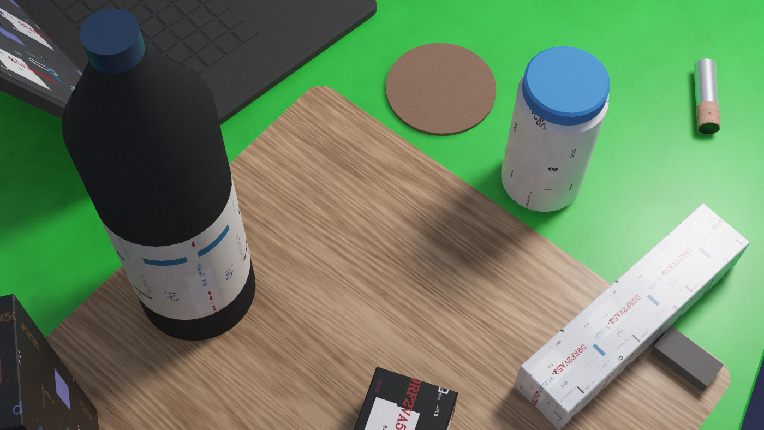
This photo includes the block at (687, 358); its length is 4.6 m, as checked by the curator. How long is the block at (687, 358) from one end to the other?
That 4.6 m doesn't fit this picture. I'd estimate 4.6 cm.

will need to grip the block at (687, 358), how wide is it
2.5 cm

